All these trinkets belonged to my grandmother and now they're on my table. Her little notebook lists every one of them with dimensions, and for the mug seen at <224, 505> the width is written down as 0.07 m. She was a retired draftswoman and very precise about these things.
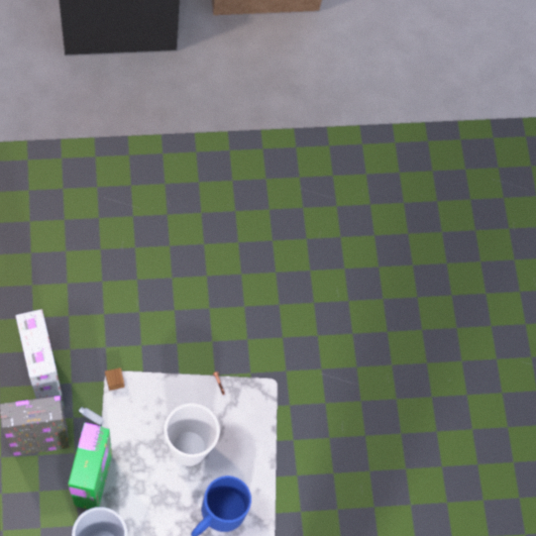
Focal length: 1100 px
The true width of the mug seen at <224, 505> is 0.07 m.
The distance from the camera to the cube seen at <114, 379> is 1.77 m.
